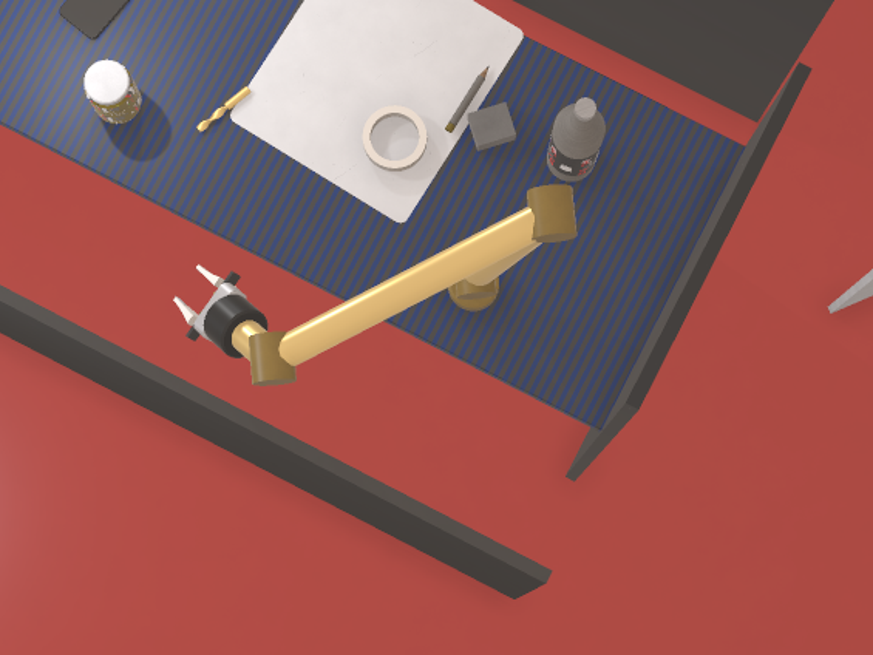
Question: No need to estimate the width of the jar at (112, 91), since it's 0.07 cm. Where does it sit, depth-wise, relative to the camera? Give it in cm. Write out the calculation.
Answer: 0.07 cm can't be right, so I'll go by the picture.
True span ≈ 6.9 cm
Edge pixels: (91, 102), (133, 81)
Apparent span = √((133 − 91)² + (102 − 81)²) = 47 px
Focal length ≈ 2050 px
Distance from the camera = focal length × true span / apparent span = 2050 × 6.9 / 47 = 301.0 cm
